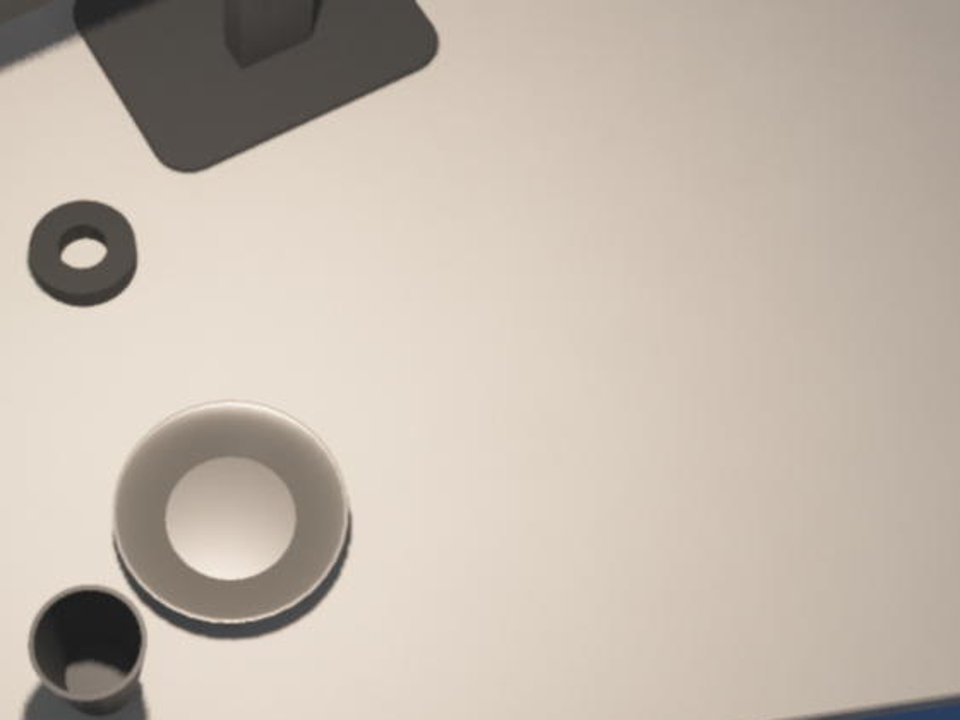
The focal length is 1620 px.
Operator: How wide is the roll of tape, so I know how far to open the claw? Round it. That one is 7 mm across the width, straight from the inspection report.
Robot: It looks closer to 7 cm, so I'd double-check that 7 mm.
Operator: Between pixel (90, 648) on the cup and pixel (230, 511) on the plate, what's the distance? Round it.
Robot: Roughly 12 cm in a straight line.
